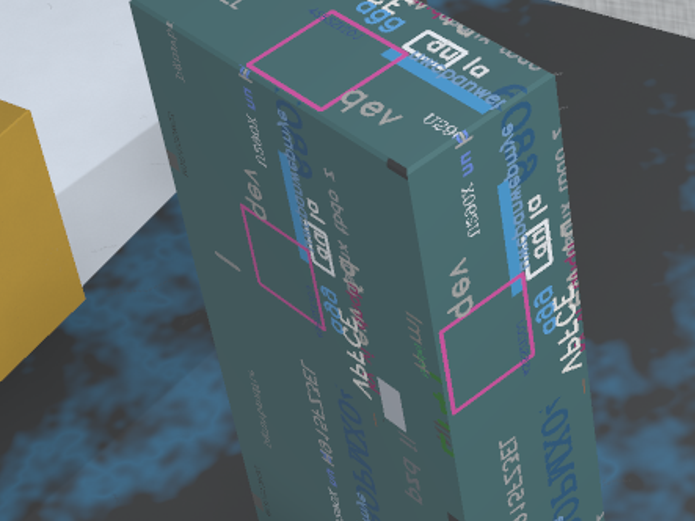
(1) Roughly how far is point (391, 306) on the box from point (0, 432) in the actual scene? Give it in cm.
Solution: approximately 21.5 cm
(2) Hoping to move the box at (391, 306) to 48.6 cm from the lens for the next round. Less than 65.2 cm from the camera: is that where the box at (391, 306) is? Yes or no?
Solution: yes
